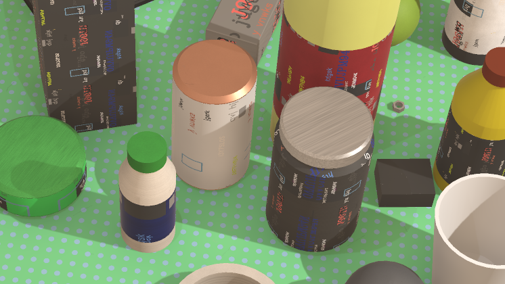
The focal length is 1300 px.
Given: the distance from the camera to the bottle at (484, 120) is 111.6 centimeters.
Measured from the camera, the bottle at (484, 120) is 111.6 centimeters away.
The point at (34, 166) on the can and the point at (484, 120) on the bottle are 39.8 centimeters apart.
